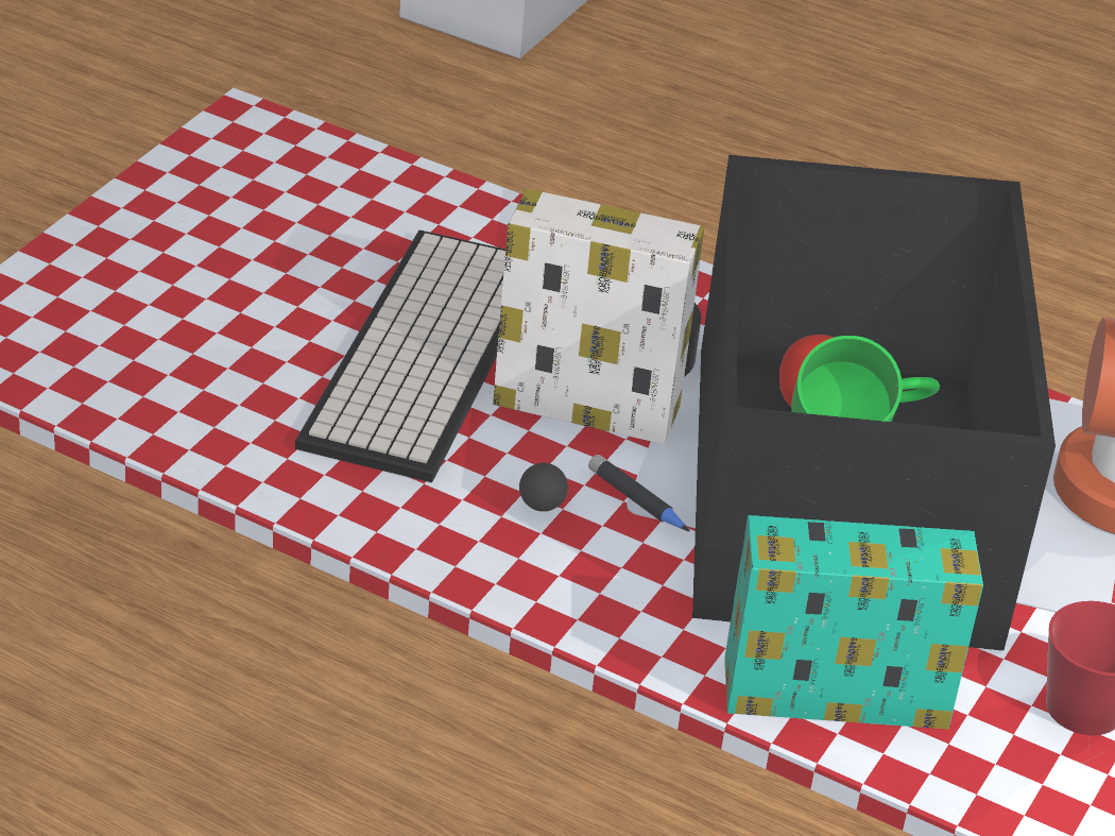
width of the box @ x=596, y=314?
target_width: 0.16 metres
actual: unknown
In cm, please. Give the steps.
Distance ≈ 236.7 cm
Edge pixels: (502, 296), (688, 336)
Apparent size = sqrt((688 - 502)^2 + (336 - 296)^2) = 190 px
Focal length ≈ 2670 px
Real size = distance * apparent size / focal length = 236.7 * 190 / 2670 = 16.8 cm
